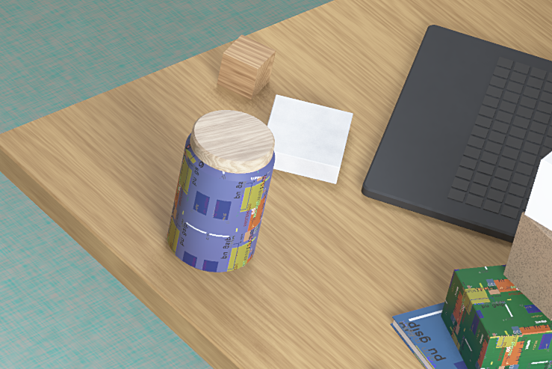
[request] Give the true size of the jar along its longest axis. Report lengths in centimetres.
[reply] around 16 centimeters
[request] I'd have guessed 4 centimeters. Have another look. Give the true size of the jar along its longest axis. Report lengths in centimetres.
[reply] around 16 centimeters
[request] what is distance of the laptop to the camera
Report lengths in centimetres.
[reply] around 294 centimeters
